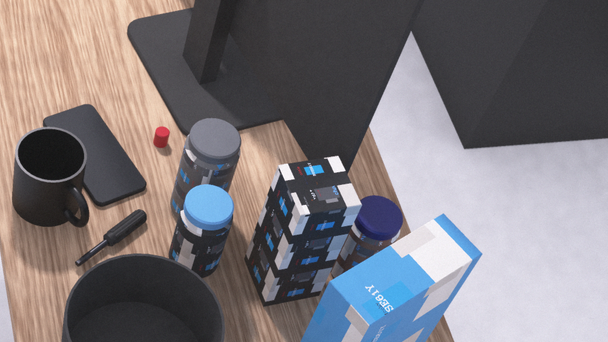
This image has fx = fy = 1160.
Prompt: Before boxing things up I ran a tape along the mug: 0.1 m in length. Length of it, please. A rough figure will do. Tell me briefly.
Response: According to the information above, 0.1 m.

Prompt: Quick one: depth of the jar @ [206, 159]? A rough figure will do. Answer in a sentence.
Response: It's 1.1 m away.

